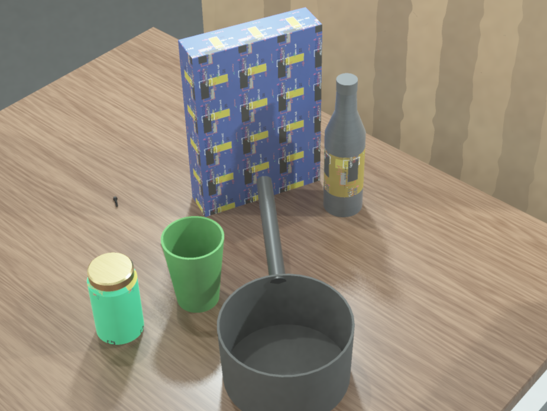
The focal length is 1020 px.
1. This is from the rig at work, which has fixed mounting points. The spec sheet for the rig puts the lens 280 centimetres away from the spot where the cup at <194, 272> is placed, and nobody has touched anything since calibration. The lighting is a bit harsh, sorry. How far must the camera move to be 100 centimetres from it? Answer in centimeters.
180 centimetres.
